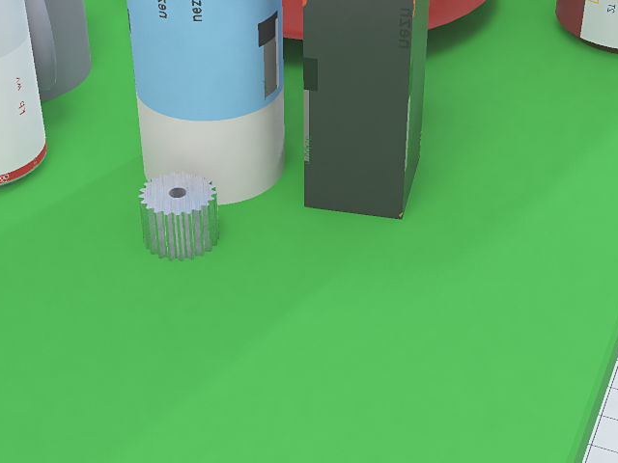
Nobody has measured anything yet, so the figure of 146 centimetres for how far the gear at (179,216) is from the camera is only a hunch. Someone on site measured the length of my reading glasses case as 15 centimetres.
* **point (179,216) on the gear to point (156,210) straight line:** 1 centimetre
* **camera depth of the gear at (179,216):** 45 centimetres
